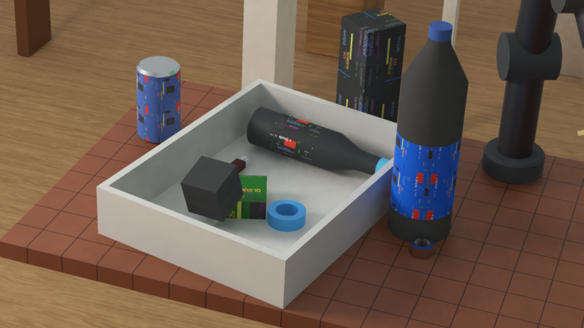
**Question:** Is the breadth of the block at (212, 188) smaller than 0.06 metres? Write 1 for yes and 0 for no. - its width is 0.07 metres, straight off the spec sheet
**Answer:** 0

